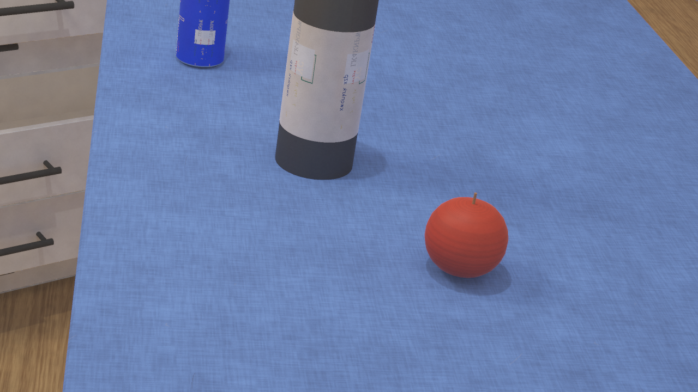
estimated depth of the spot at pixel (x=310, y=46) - 114.4 centimetres
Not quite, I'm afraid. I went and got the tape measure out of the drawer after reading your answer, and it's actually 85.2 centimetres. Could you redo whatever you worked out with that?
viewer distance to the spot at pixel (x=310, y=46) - 85.2 centimetres
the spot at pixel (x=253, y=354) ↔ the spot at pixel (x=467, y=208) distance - 17.1 centimetres
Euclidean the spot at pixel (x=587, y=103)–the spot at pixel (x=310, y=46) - 33.2 centimetres
